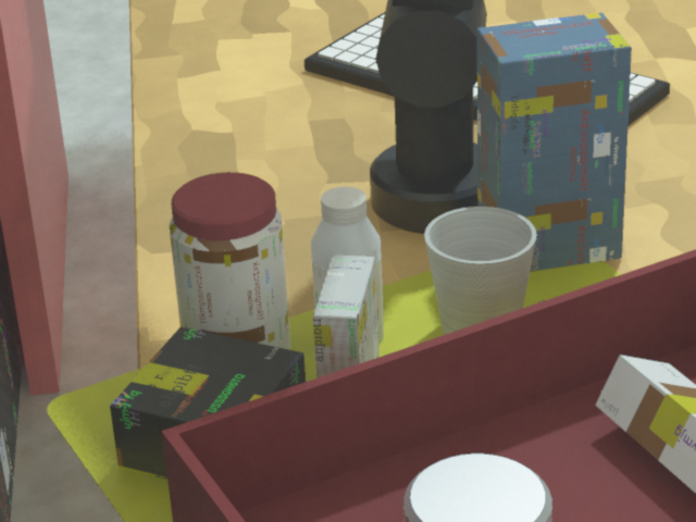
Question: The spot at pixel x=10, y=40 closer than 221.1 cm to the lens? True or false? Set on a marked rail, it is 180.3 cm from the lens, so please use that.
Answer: true

